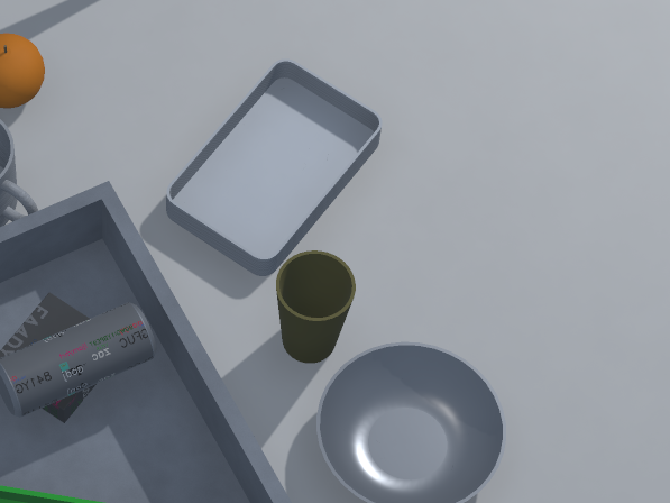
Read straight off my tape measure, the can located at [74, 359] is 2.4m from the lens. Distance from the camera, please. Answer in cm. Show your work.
Distance: about 240.0 cm (your figure)
So the depth is 240.0 cm.
